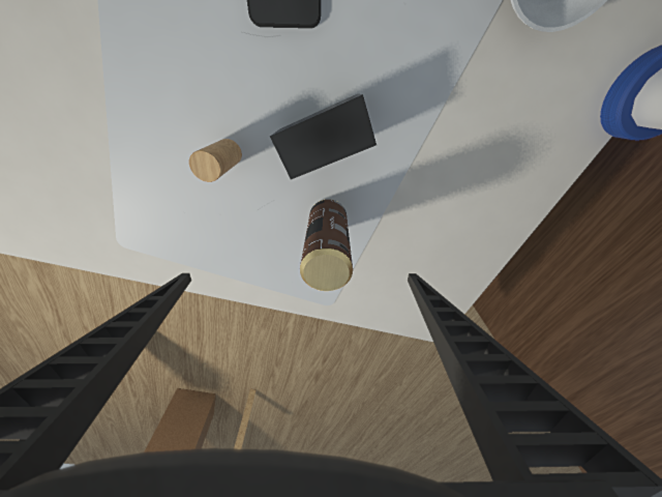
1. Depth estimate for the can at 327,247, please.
234 millimetres
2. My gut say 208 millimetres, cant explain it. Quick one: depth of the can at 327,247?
234 millimetres
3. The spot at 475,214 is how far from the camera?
357 millimetres
